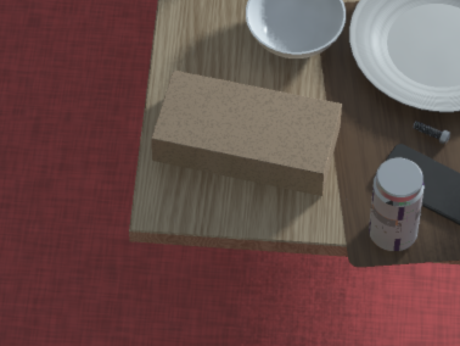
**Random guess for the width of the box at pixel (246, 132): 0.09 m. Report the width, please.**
It's about 0.13 m across.

